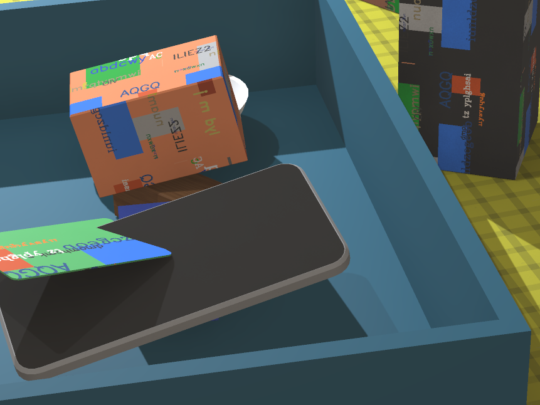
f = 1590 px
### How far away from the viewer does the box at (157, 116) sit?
roughly 31.8 inches

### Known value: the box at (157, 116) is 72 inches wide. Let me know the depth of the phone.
roughly 28.3 inches

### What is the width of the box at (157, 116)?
That 72 inches doesn't fit this picture. I'd estimate 3.3 inches.

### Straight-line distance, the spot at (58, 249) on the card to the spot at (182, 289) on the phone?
roughly 2.3 inches

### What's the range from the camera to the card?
roughly 28.4 inches

